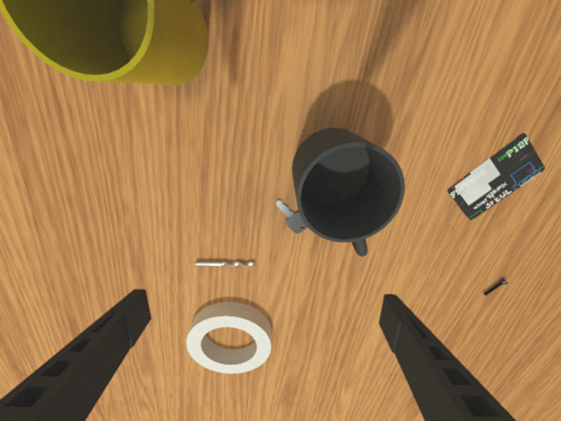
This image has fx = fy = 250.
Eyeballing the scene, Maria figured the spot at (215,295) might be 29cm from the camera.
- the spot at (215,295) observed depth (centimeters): 33.7
